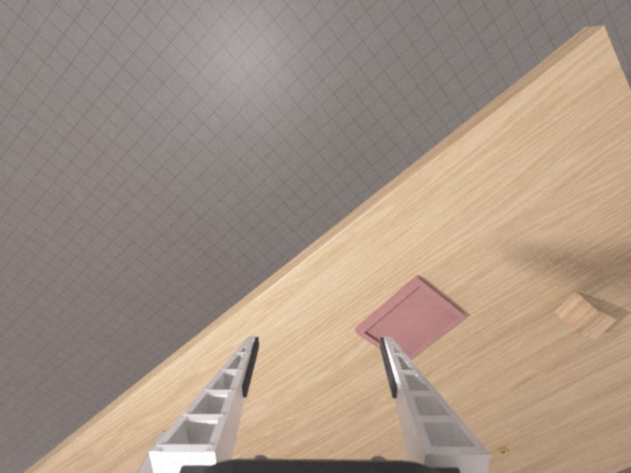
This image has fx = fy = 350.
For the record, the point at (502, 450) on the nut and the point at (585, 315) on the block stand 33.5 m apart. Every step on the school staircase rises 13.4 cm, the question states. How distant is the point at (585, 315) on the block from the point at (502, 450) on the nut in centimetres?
33.5 m can't be right. It looks like about 33.5 cm.
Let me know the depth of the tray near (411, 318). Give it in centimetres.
About 48.3 cm
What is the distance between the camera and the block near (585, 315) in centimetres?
About 44.8 cm
